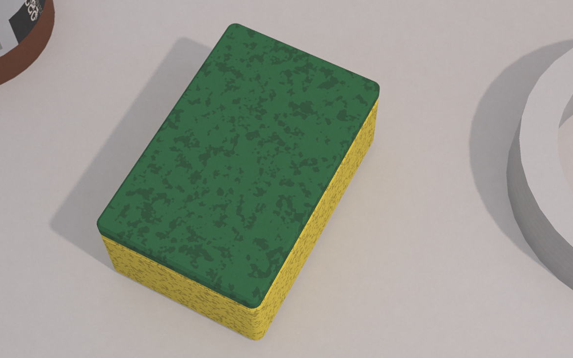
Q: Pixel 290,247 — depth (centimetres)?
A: Around 30.7 cm
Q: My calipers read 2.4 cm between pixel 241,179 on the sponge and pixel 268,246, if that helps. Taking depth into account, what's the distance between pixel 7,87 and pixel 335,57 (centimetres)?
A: Around 12 cm
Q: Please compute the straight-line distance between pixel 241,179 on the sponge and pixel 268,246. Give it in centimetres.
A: 2.4 cm
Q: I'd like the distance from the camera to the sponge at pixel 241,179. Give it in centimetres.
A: Around 30.9 cm
